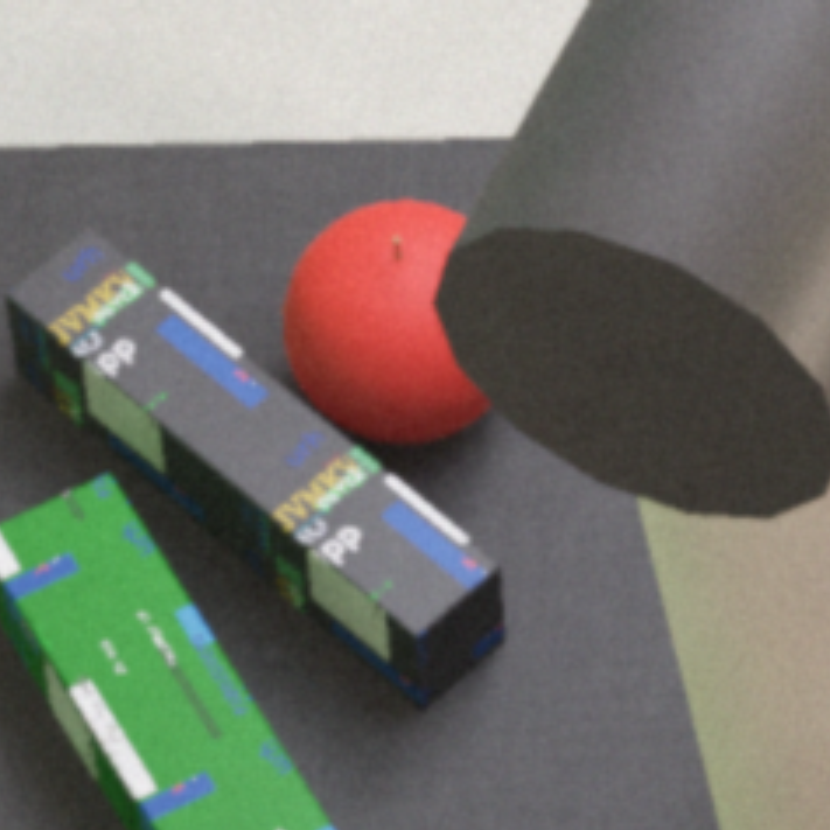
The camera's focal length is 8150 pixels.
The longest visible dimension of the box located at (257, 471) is 0.19 m.
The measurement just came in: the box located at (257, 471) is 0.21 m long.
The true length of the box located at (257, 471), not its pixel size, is 0.21 m.
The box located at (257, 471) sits 2.78 m from the camera.
